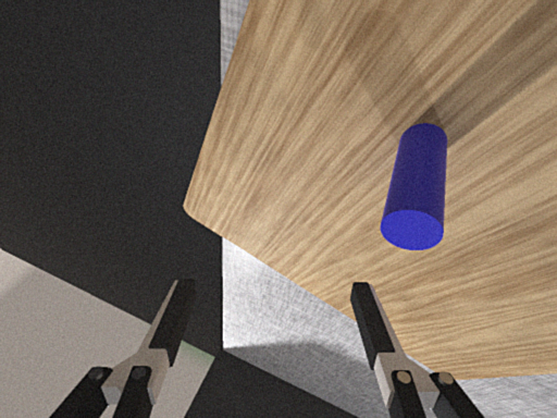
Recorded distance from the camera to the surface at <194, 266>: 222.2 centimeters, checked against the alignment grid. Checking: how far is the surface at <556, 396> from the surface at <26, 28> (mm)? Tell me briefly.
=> Straight line: 1871 millimeters.
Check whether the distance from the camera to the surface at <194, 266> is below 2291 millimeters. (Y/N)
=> Y
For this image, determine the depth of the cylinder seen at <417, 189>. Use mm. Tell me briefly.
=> 148 millimeters from the camera.
